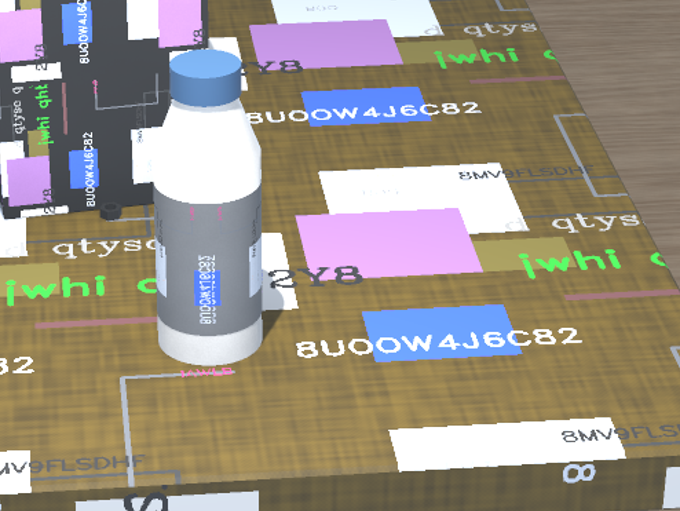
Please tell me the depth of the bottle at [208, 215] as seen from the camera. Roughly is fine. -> ~95 cm
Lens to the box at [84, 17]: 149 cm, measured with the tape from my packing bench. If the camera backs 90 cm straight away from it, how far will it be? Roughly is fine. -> 239 cm
